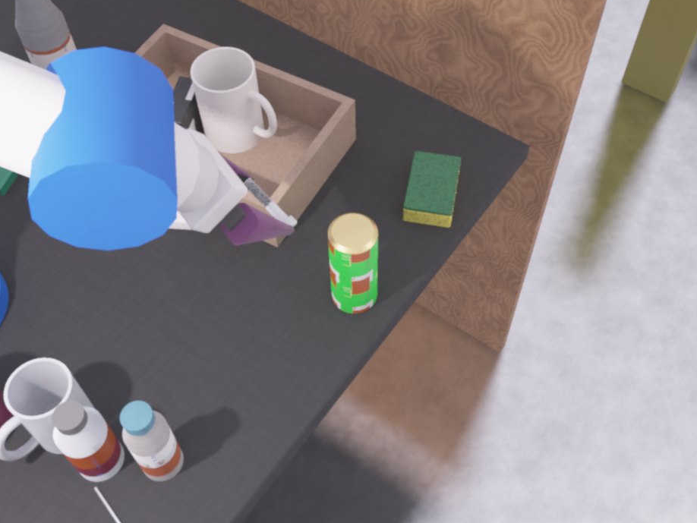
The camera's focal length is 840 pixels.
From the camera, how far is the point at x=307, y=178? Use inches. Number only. 40.7
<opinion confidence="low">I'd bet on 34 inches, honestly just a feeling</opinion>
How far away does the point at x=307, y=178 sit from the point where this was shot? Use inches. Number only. 40.7
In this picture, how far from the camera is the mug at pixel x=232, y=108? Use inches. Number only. 41.3
